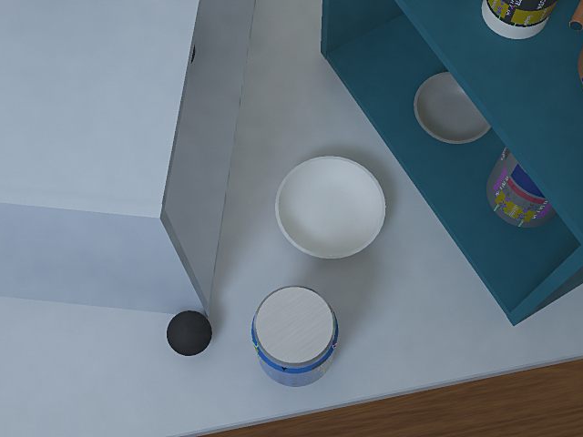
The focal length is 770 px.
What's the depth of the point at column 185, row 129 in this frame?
Roughly 763 mm.
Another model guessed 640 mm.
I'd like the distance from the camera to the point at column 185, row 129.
Roughly 763 mm.
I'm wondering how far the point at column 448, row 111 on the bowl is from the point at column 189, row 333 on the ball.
Roughly 334 mm.
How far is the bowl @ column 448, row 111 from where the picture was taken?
Roughly 760 mm.
